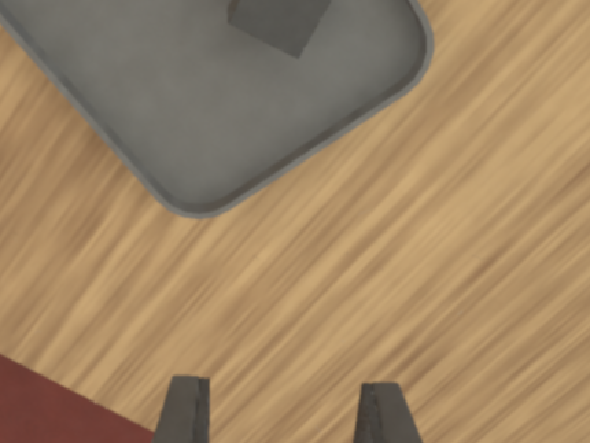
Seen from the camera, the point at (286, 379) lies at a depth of 14.1 in.
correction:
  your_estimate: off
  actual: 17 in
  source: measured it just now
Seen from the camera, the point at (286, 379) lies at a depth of 17 in.
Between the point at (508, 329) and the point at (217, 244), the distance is 7.9 in.
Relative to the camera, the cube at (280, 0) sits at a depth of 10.8 in.
